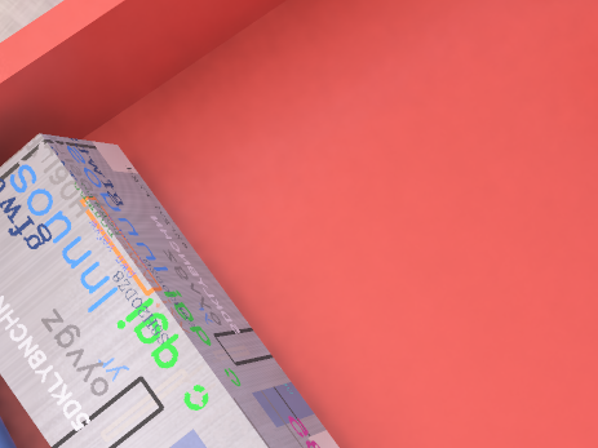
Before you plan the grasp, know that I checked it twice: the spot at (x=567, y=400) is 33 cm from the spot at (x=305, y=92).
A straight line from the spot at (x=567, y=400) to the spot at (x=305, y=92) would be 33 cm long.
